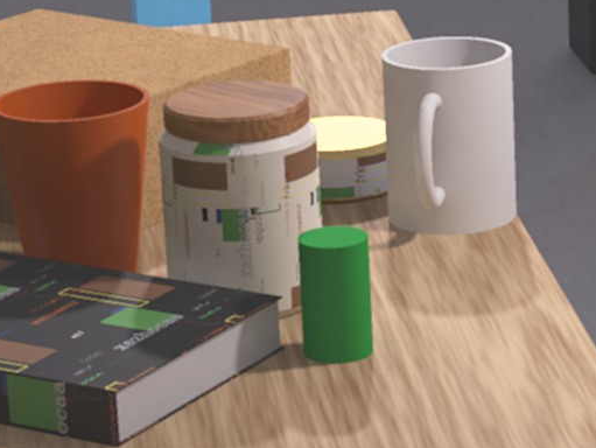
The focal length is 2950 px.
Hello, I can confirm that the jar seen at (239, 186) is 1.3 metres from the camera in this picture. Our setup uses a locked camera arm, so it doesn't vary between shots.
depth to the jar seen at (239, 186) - 1.3 metres
